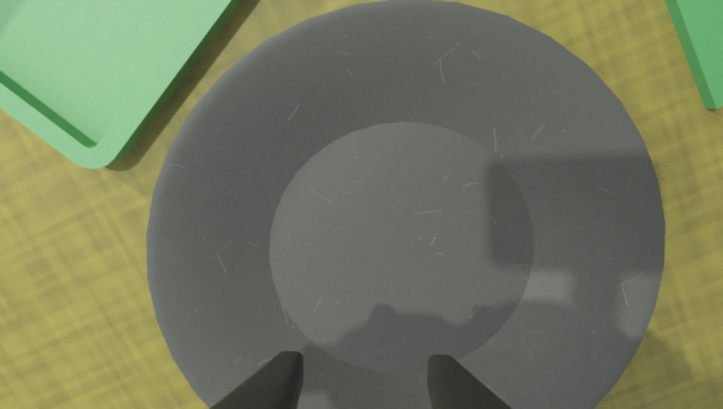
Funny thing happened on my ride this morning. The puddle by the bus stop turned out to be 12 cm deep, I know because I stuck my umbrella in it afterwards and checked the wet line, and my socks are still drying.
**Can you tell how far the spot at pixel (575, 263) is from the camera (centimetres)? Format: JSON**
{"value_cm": 17.5}

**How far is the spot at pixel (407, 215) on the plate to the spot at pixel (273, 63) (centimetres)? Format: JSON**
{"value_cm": 6.5}

